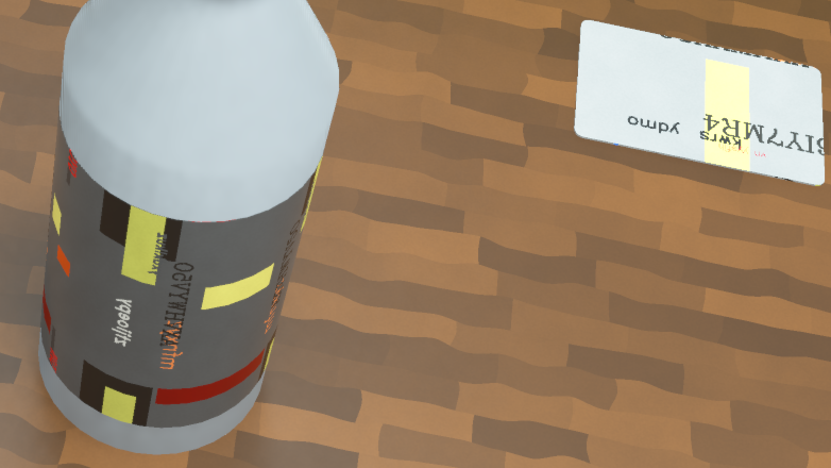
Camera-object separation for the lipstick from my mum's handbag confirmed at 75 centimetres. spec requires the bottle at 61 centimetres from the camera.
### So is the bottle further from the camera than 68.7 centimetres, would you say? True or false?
False.

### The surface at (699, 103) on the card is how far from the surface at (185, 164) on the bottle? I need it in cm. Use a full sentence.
From the surface at (185, 164) on the bottle to the surface at (699, 103) on the card it is 27.3 centimetres.

